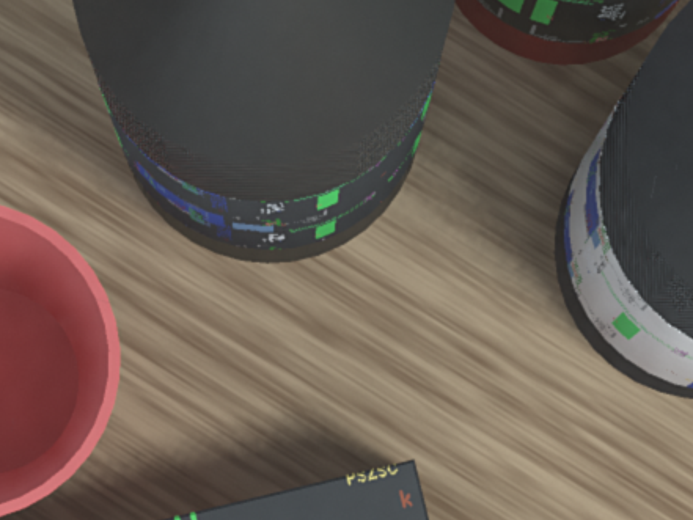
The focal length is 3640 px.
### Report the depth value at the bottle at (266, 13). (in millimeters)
about 777 millimetres

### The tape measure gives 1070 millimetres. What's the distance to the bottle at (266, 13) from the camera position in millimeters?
1070 millimetres

